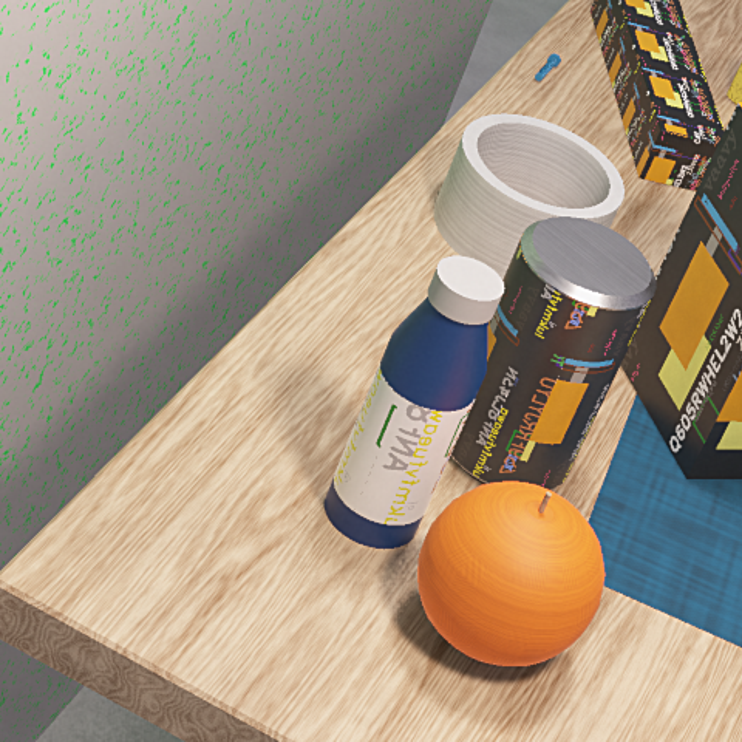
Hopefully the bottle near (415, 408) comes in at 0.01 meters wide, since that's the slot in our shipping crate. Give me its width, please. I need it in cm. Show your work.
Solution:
Distance from the camera: about 106.5 cm
Edge pixels: (371, 381), (465, 422)
Size in pixels = sqrt((465 - 371)^2 + (422 - 381)^2) = 103 px
Focal length: about 2470 px
Real size = distance from the camera * size in pixels / focal length = 106.5 * 103 / 2470 = 4.4 cm
